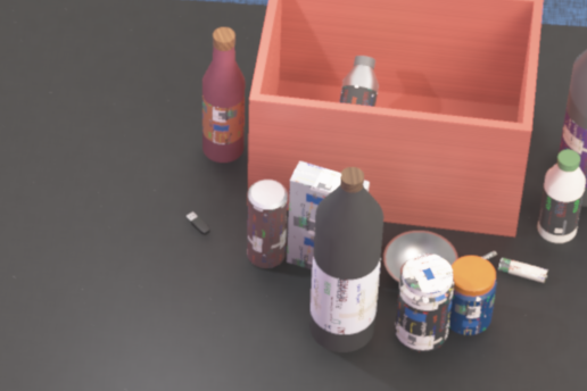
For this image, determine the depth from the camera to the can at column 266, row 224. 10.6 feet
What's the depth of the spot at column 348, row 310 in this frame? 10.3 feet
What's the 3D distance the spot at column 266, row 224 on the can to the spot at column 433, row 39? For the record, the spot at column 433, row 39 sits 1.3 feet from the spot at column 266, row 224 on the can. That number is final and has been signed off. 1.3 feet
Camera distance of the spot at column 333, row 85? 11.2 feet
